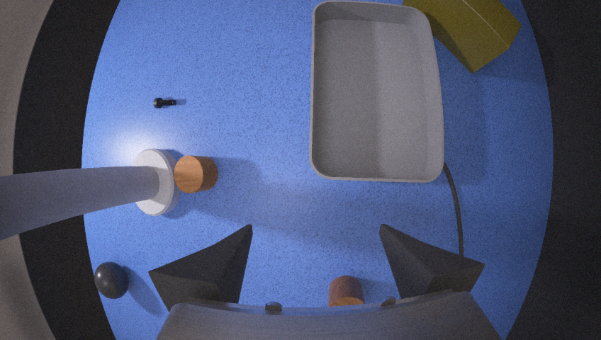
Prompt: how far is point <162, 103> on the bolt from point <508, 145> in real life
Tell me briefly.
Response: approx 461 millimeters

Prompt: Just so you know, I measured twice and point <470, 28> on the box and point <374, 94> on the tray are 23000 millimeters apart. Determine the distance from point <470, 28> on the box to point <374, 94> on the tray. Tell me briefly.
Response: That 23000 millimeters doesn't fit this picture. I'd estimate 138 millimeters.

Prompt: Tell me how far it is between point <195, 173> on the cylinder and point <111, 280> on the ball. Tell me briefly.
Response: They're about 255 millimeters apart.

